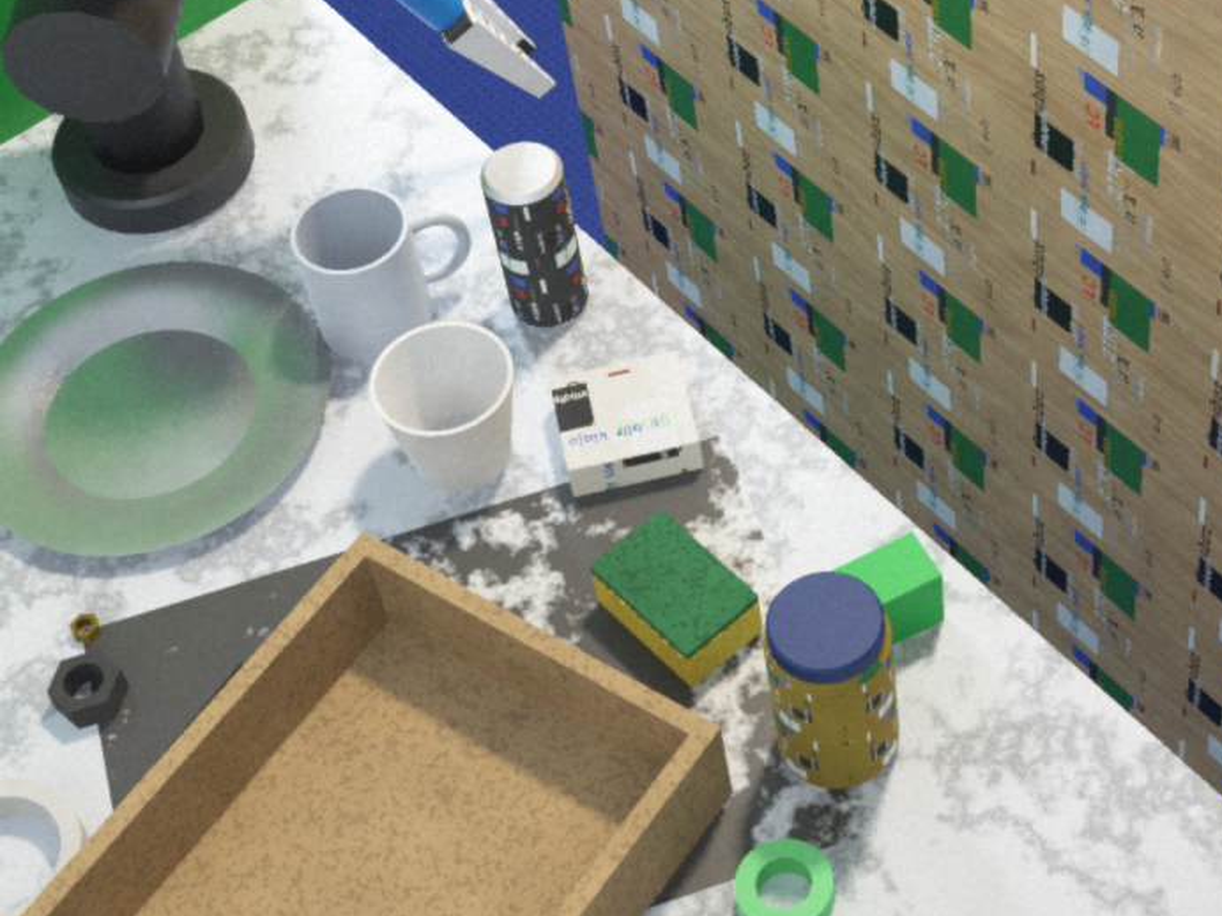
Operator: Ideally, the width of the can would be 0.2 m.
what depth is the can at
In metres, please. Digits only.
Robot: 1.65
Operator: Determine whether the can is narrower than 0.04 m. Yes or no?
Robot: No
